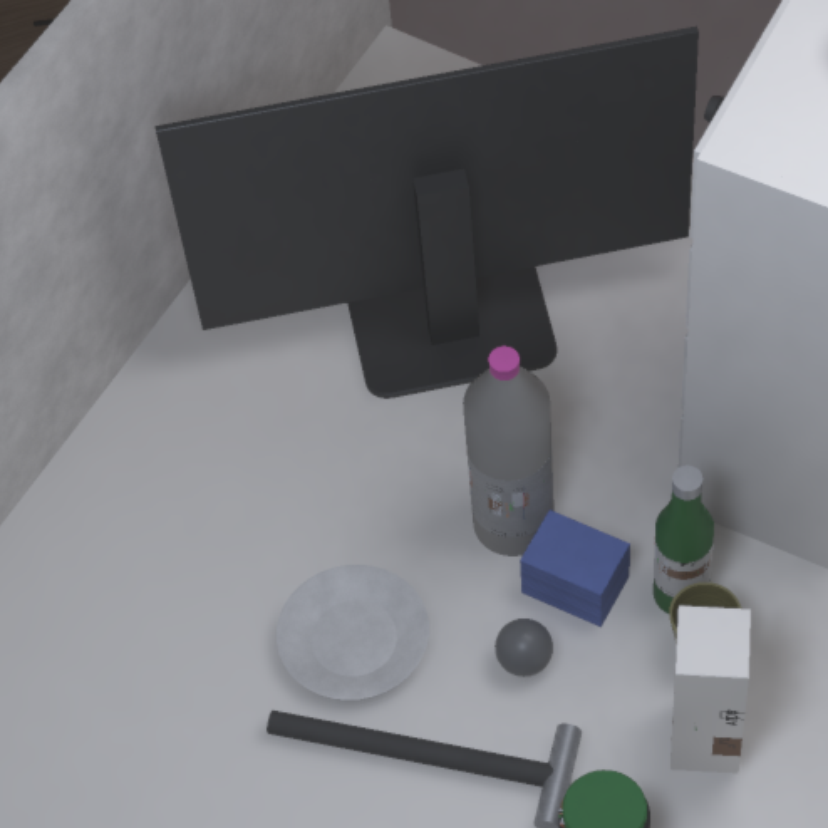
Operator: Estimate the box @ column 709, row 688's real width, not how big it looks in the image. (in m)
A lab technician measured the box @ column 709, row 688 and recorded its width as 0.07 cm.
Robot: I think there's been a mix-up: it looks like 0.07 metres, not 0.07 cm.
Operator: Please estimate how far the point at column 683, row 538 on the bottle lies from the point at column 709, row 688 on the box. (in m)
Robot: Around 0.19 metres, point to point.
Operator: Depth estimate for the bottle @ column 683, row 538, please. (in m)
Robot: About 2.53 metres.
